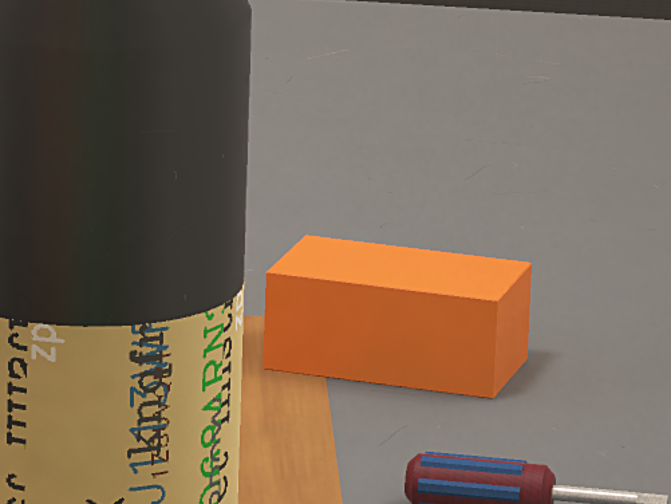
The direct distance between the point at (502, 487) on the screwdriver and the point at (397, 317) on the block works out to 0.5 feet.
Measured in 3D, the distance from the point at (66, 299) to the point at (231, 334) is 0.2 feet.
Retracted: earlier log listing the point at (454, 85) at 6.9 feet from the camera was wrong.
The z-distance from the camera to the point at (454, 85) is 7.2 feet.
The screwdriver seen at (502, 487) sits 5.5 feet from the camera.
